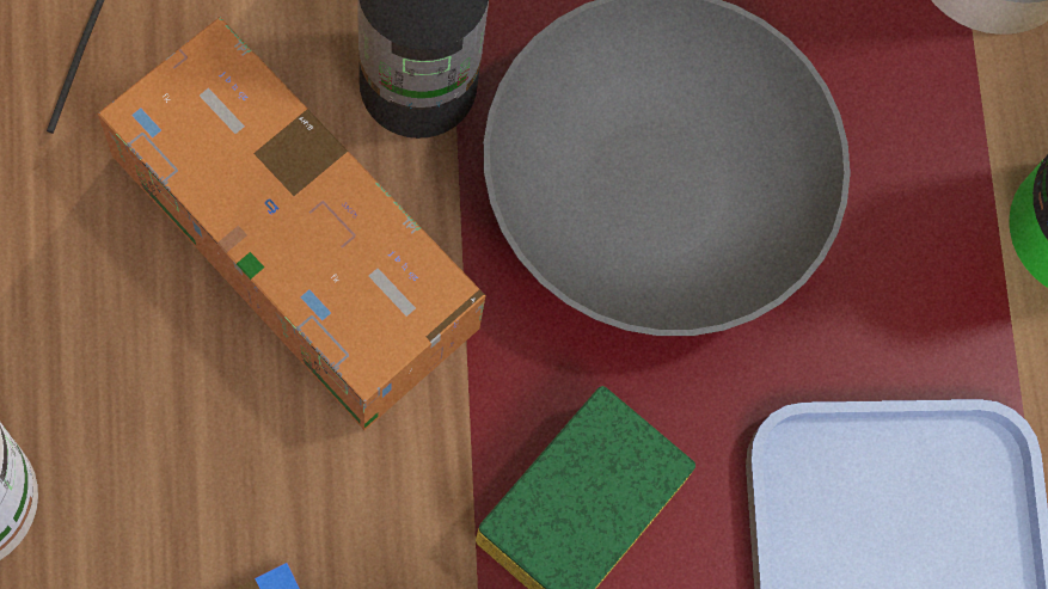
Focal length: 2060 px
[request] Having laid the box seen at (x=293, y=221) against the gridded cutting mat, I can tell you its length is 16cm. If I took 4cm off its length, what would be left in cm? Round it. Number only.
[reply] 12
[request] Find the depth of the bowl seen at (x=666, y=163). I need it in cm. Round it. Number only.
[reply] 85
